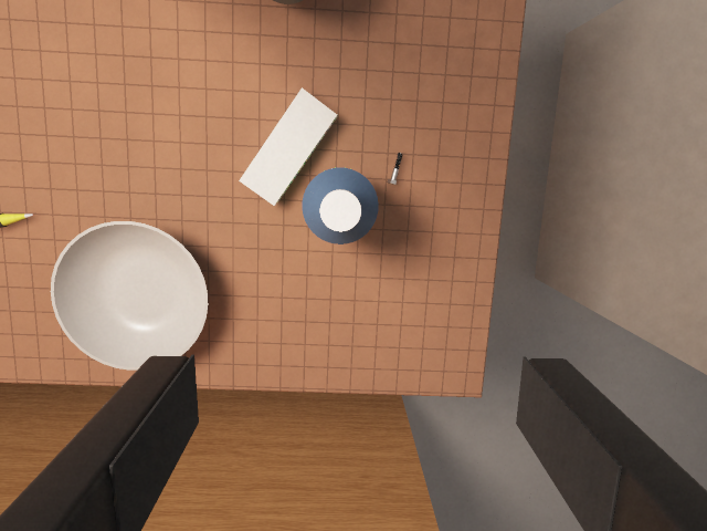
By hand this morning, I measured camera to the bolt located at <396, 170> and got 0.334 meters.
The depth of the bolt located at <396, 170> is 0.334 meters.
